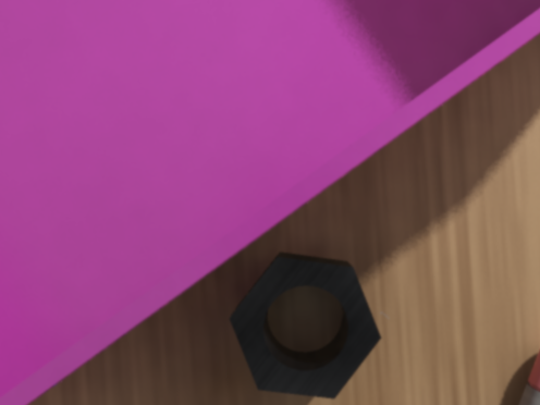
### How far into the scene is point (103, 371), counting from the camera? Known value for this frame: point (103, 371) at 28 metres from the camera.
It looks closer to 0.146 metres, so I'd double-check that 28 metres.

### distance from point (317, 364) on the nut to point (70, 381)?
0.066 metres

